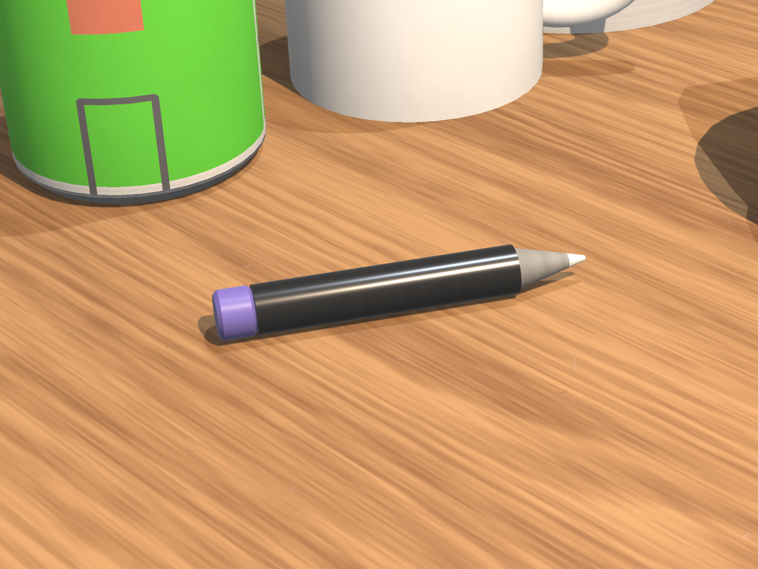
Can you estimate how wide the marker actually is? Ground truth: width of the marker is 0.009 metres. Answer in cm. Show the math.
Physical size = 0.9 cm (as stated)
No estimate is needed, so the answer is 0.9 cm.
